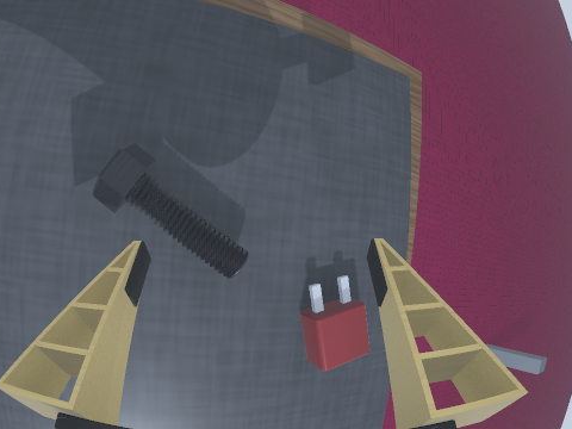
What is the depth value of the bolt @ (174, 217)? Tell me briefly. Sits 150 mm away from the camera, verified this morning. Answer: Using the given value, 150 mm.
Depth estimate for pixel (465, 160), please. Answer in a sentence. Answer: It's 1328 mm away.
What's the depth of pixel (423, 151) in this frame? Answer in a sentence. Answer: The camera is 1203 mm from pixel (423, 151).
